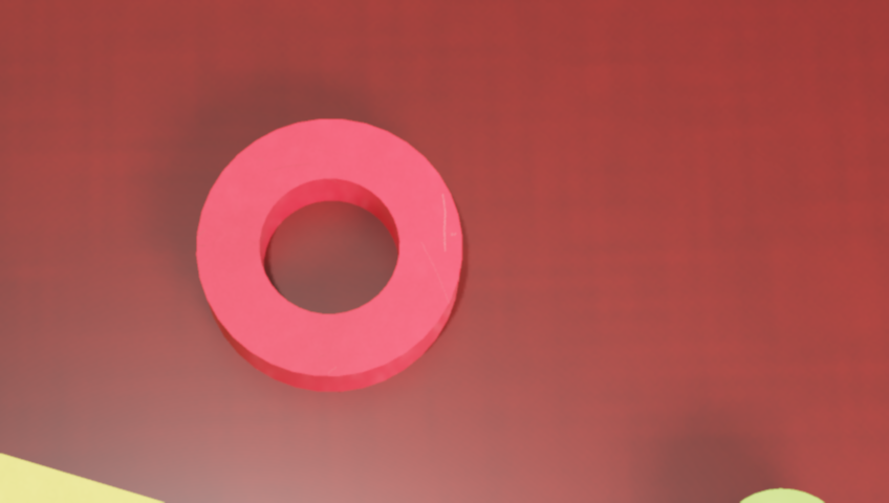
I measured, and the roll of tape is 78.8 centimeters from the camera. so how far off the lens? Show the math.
Depth = 78.8 cm (your figure)
No estimate is needed, so the answer is 78.8 cm.
